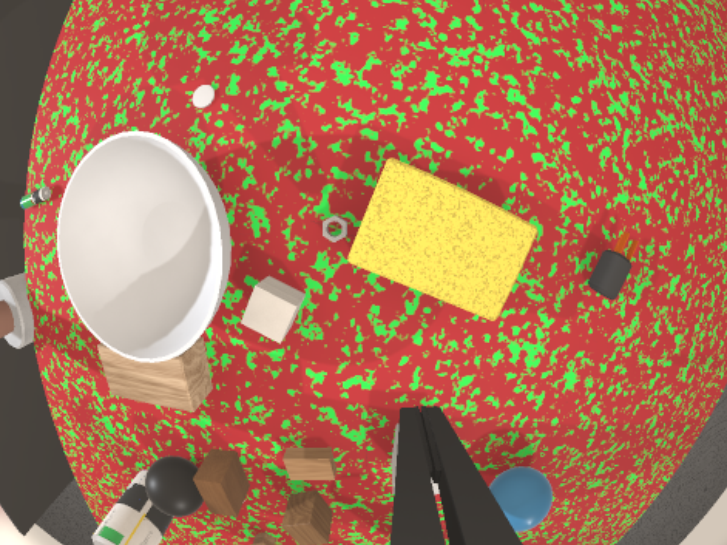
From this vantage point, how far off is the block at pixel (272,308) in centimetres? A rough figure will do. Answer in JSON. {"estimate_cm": 21}
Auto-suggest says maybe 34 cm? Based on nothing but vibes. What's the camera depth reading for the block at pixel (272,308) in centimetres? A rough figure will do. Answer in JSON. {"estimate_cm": 21}
